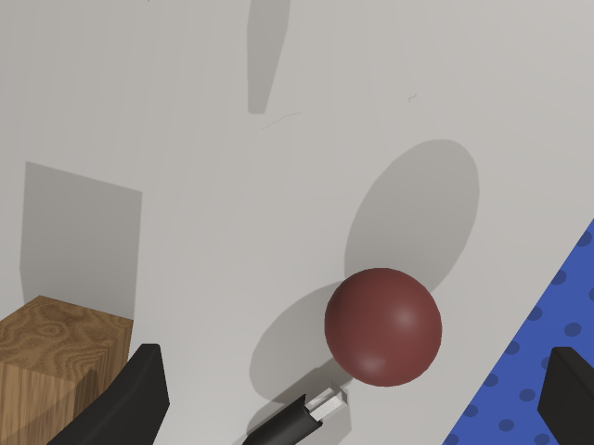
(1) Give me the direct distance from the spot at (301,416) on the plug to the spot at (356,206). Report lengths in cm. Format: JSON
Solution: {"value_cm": 9.4}
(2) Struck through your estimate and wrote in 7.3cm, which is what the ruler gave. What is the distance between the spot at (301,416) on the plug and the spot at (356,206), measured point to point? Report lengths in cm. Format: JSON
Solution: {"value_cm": 7.3}
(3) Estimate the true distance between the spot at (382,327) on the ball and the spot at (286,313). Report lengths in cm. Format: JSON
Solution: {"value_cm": 4.4}
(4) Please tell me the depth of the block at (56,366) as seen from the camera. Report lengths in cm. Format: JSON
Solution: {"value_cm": 11.8}
